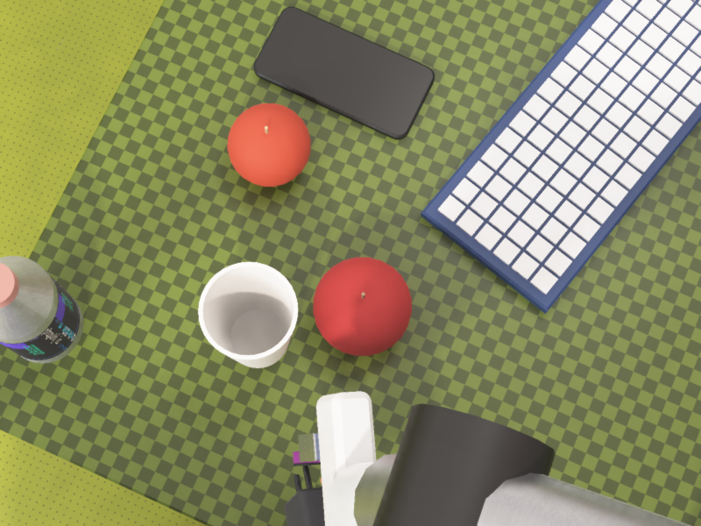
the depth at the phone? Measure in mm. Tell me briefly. 1048 millimetres.
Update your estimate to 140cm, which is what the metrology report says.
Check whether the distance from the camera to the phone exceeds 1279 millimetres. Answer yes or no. Yes.
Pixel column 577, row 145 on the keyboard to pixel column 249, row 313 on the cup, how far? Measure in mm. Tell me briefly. 407 millimetres
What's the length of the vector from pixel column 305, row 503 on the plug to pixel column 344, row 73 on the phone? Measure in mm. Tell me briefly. I get 508 millimetres.
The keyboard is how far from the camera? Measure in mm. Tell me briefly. 1373 millimetres.
